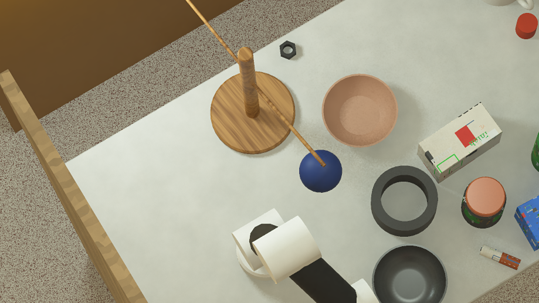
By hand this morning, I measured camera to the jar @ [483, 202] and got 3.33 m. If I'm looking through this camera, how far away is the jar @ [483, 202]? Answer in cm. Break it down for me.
Distance from the camera = 333.0 cm (as stated)
There's nothing to calculate: the depth is 333.0 cm.
